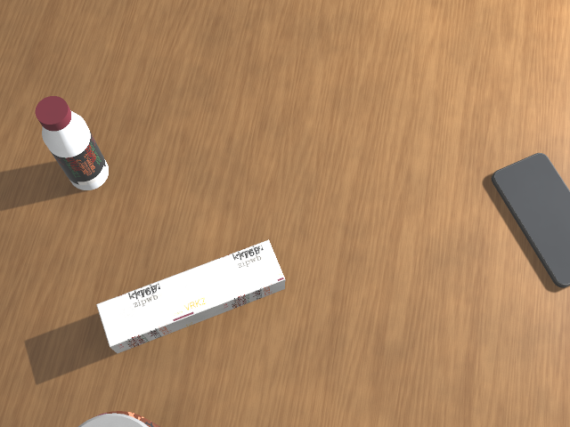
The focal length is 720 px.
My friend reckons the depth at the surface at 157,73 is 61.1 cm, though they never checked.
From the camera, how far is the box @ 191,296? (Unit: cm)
70.1

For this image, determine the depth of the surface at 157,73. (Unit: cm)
83.5

